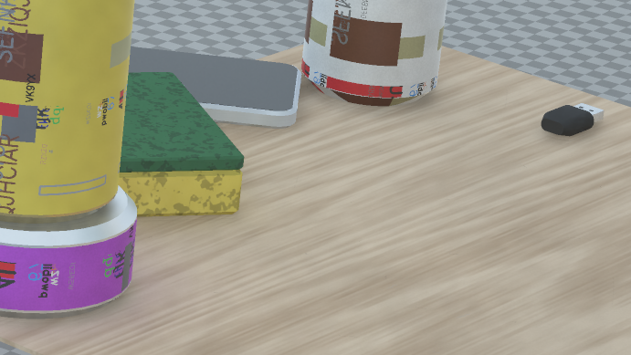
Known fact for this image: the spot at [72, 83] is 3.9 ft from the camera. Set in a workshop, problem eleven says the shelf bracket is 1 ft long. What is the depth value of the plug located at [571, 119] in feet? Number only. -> 4.7
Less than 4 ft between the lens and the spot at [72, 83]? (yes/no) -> Yes.
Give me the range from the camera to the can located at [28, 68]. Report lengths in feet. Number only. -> 3.9
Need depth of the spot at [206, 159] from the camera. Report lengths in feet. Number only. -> 4.3
